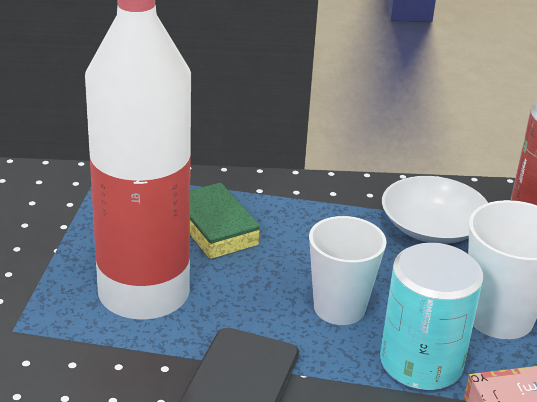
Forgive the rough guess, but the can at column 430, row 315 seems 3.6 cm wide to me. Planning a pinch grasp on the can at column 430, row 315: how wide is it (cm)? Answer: 7.2 centimetres
